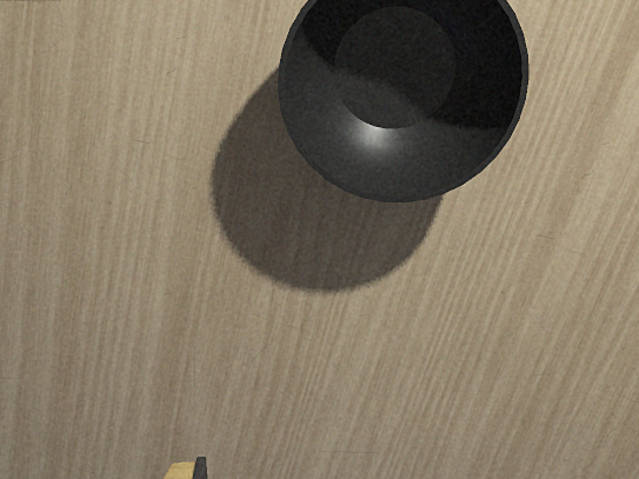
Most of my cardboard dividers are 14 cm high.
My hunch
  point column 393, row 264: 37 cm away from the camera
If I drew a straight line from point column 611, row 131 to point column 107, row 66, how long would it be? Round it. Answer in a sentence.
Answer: The distance from point column 611, row 131 to point column 107, row 66 is 26 cm.
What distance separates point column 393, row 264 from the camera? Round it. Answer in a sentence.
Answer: The camera is separated from point column 393, row 264 by 41 cm.
